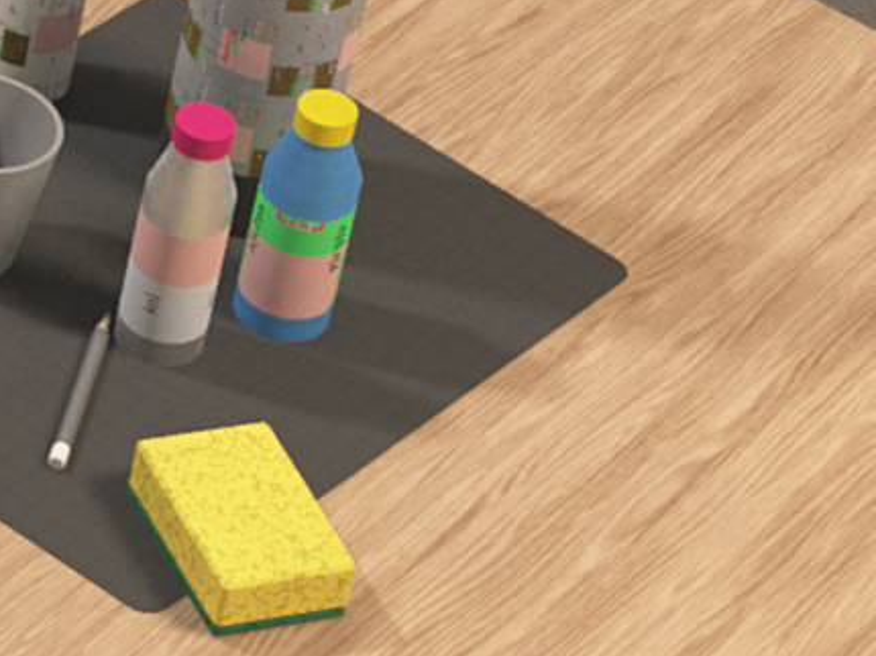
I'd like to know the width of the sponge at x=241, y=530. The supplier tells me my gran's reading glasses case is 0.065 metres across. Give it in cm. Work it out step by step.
Depth ≈ 291.6 cm
Edge pixels: (174, 569), (307, 489)
Size in pixels = sqrt((307 - 174)^2 + (569 - 489)^2) = 155 px
Focal length ≈ 6100 px
Physical size = depth * size in pixels / focal length = 291.6 * 155 / 6100 = 7.4 cm
